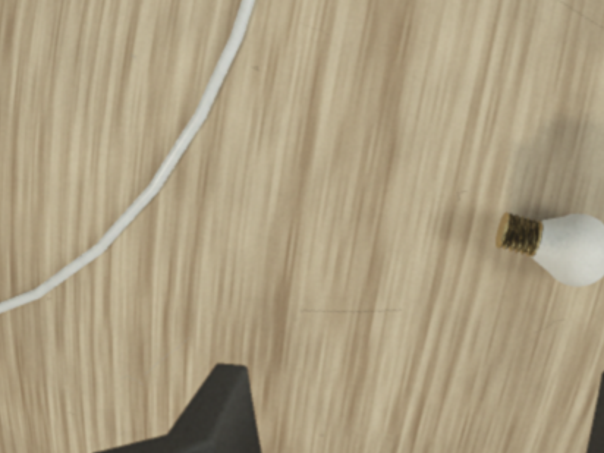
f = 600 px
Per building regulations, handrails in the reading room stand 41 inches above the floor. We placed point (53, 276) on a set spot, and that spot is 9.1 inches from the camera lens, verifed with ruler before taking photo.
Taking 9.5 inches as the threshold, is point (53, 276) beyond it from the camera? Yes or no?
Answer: no
